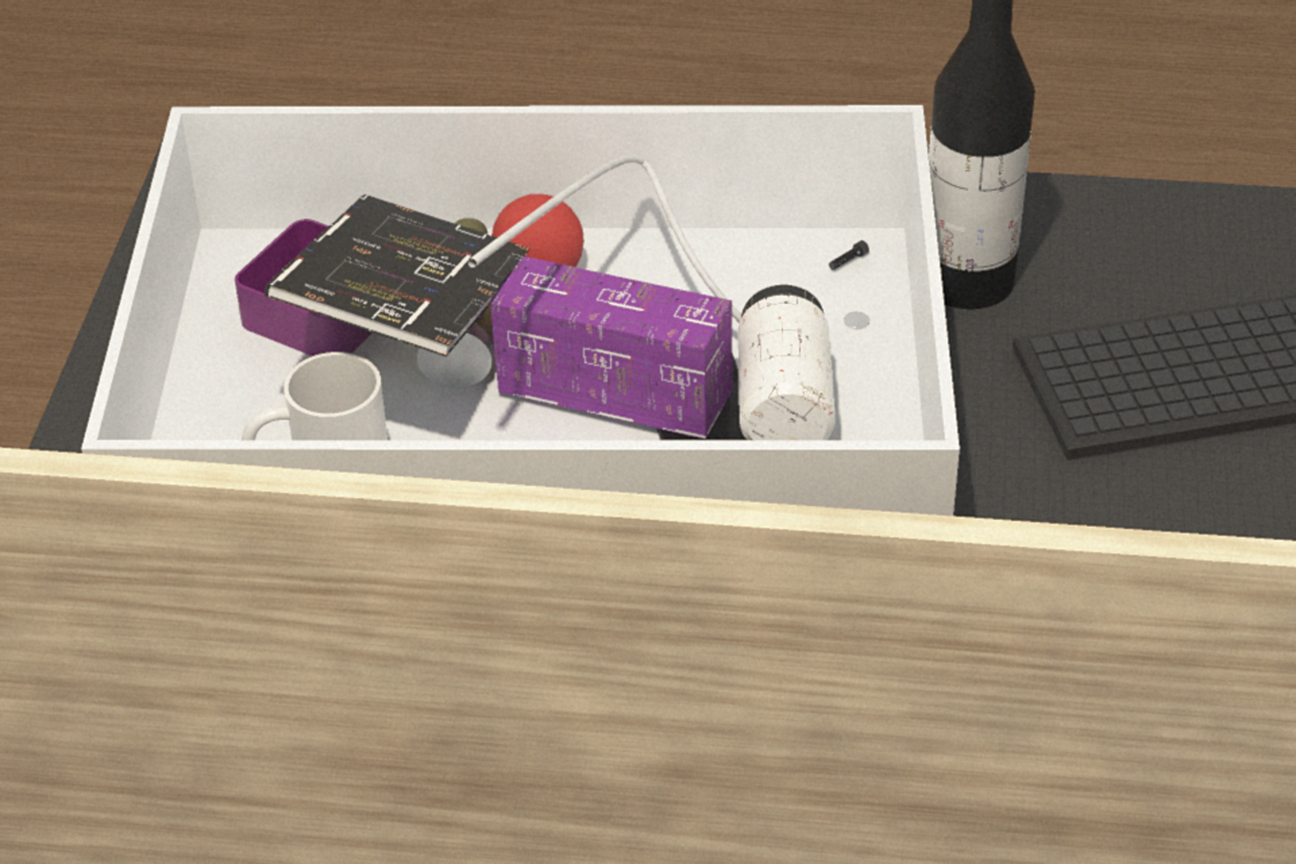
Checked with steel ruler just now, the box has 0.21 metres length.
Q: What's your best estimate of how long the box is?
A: It's 0.21 metres long.
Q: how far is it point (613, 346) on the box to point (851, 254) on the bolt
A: Straight line: 0.32 metres.
